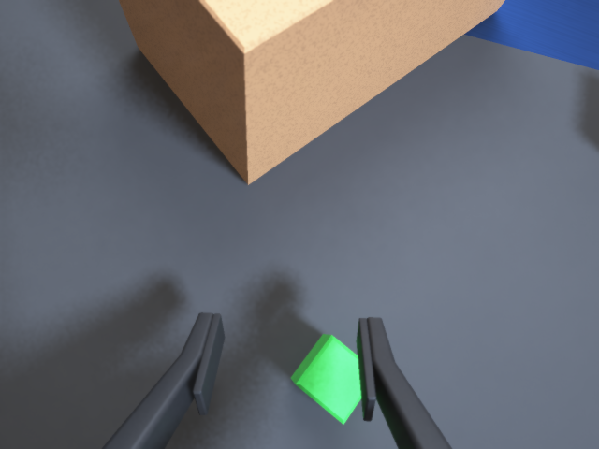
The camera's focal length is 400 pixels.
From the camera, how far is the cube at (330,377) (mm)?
145 millimetres
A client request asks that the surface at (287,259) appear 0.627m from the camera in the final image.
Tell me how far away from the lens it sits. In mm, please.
175 millimetres
